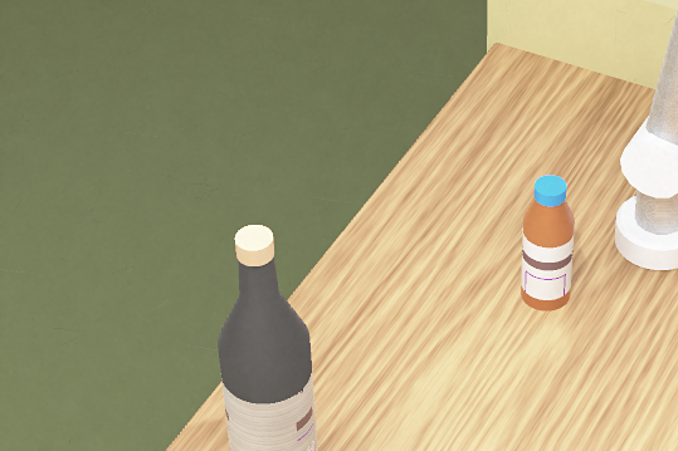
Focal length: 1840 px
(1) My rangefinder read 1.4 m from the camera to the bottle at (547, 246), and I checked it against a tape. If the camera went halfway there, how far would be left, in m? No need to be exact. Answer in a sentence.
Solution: It works out to 0.7 m.
